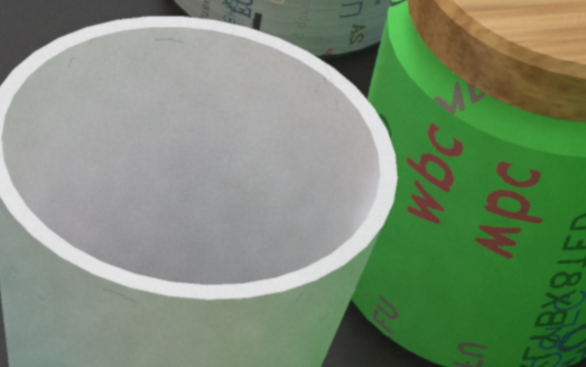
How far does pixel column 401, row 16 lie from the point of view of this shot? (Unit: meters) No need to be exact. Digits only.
0.37

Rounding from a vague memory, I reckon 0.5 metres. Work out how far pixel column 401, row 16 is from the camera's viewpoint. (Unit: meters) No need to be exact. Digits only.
0.37

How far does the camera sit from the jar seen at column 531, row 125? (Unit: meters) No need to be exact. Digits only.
0.35

